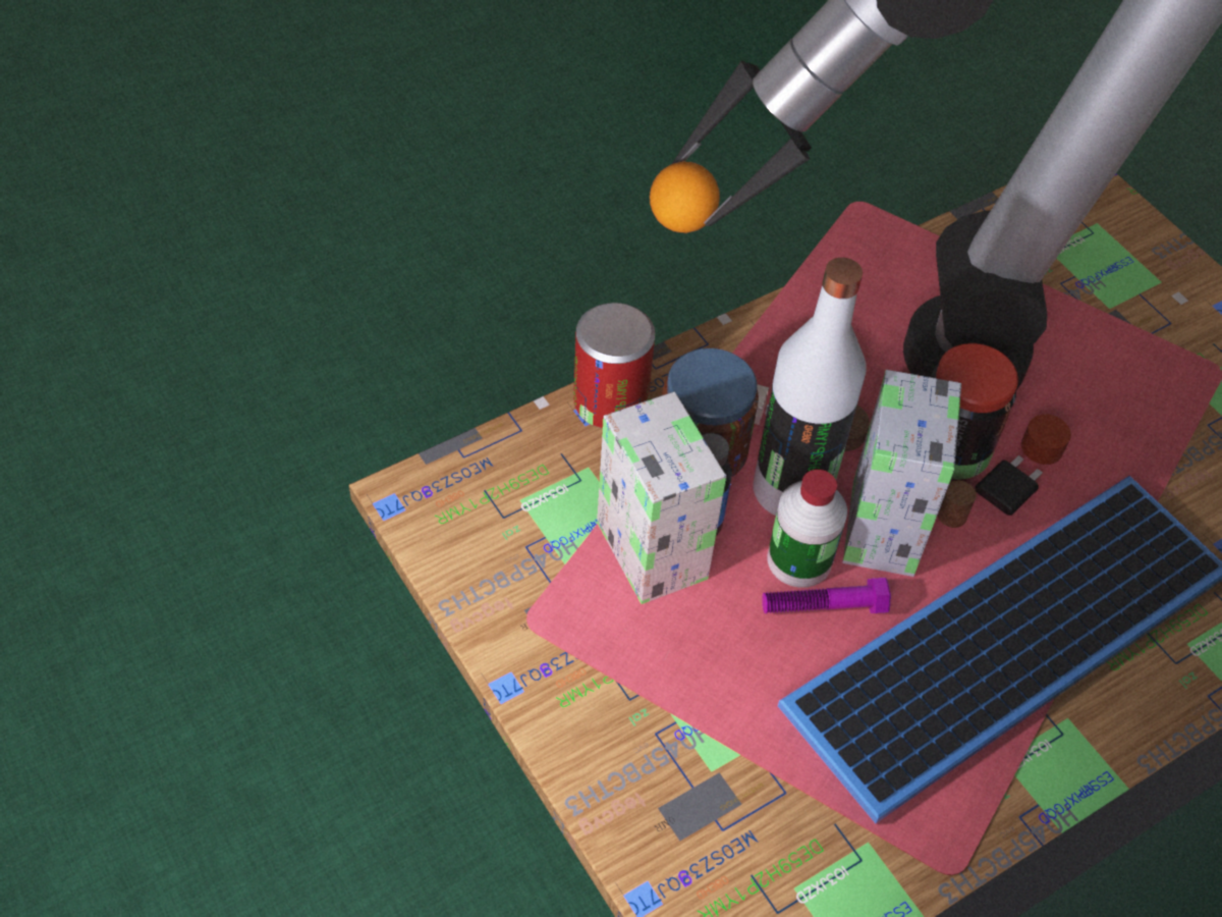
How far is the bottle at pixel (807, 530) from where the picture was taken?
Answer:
approximately 4.4 ft
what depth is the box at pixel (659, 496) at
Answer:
approximately 4.2 ft
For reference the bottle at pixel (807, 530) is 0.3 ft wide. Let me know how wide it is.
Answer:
0.3 ft
